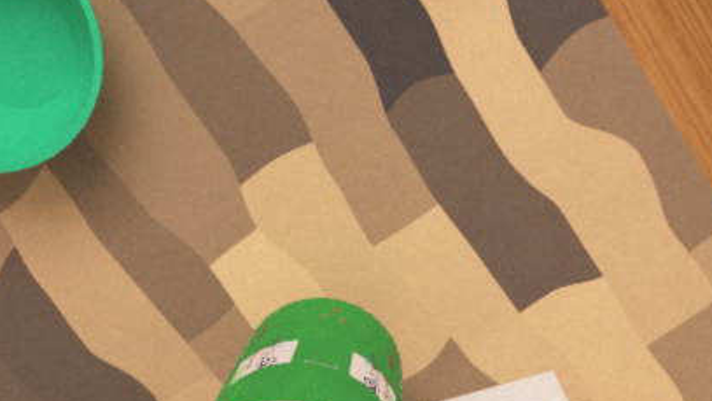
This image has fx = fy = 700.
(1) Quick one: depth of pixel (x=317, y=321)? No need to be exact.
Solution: 29 centimeters.
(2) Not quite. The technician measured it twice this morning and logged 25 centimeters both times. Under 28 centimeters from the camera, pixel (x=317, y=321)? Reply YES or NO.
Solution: YES.
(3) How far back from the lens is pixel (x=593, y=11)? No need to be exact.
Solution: 25 centimeters.
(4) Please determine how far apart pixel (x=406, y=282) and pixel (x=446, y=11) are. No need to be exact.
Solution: 10 centimeters.
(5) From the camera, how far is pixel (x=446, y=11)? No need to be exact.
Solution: 26 centimeters.
